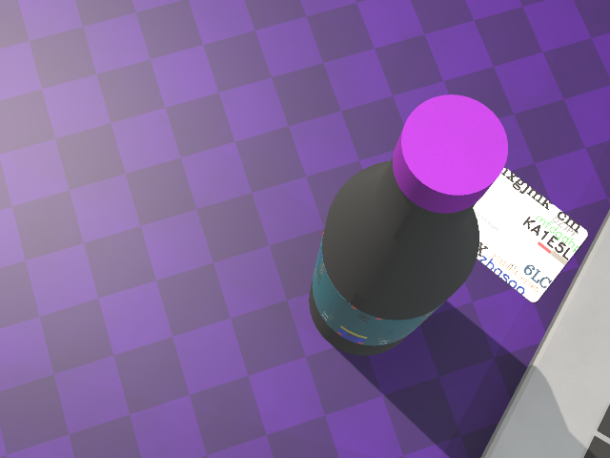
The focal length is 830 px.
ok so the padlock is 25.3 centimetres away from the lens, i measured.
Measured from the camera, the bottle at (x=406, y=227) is 26.3 centimetres away.
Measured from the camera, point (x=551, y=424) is 42.6 centimetres away.
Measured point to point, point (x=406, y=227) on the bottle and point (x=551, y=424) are 21.4 centimetres apart.
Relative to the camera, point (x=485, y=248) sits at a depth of 46.2 centimetres.
